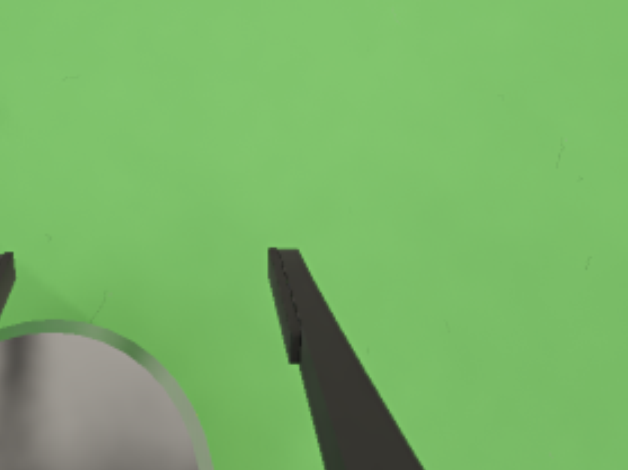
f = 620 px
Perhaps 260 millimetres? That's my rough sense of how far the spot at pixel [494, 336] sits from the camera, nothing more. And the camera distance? ~230 millimetres
